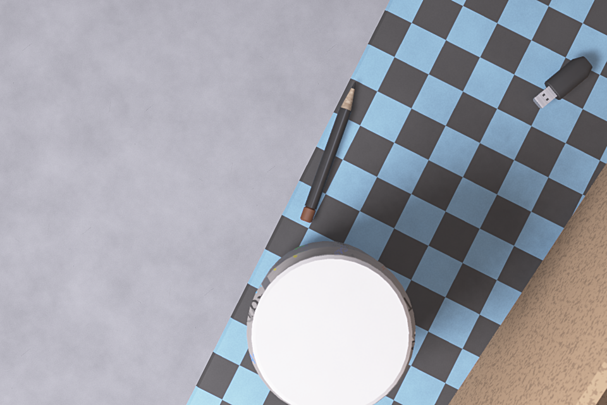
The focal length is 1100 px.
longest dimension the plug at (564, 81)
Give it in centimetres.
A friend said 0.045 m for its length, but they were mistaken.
about 4.1 centimetres

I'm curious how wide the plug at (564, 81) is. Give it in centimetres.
about 1.4 centimetres

